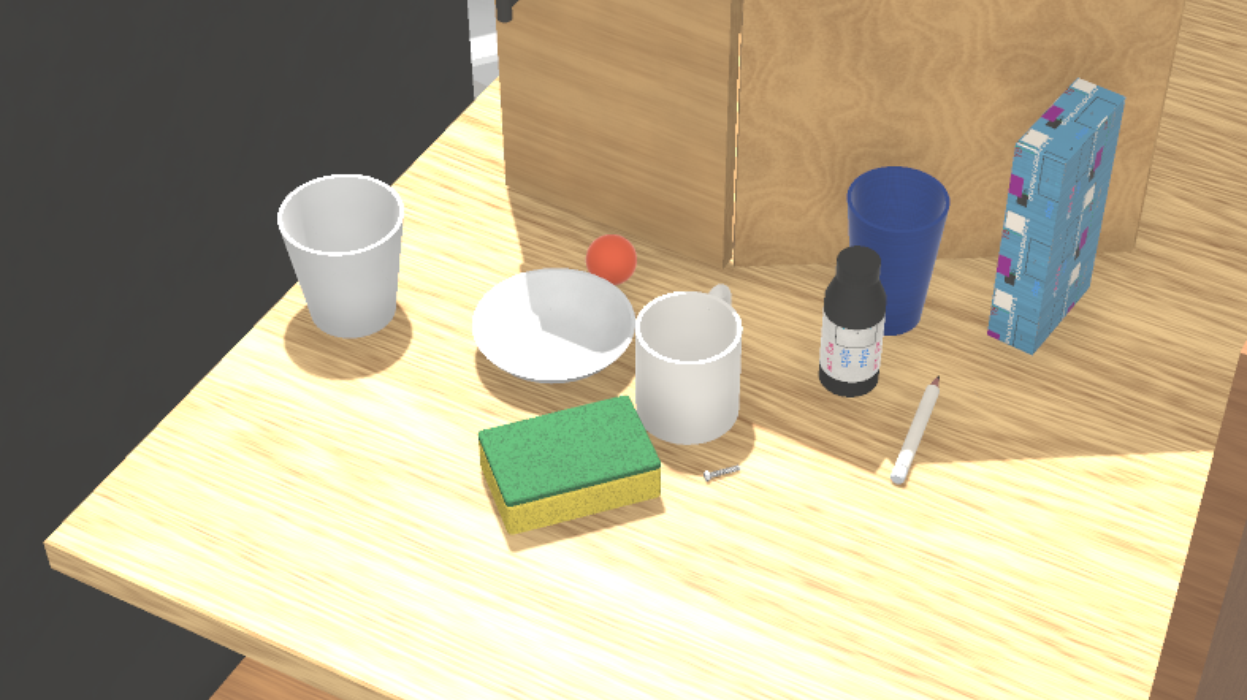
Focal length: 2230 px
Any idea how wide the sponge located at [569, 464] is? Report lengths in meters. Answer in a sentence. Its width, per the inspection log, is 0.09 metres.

Width-wise, the sponge located at [569, 464] comes in at 0.09 metres.

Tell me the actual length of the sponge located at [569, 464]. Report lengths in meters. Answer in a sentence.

The longest visible dimension of the sponge located at [569, 464] is 0.13 metres.

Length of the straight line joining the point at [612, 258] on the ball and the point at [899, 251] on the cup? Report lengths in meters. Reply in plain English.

Straight-line distance, the point at [612, 258] on the ball to the point at [899, 251] on the cup: 0.26 metres.

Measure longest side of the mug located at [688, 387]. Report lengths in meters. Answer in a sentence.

The true length of the mug located at [688, 387], not its pixel size, is 0.13 metres.

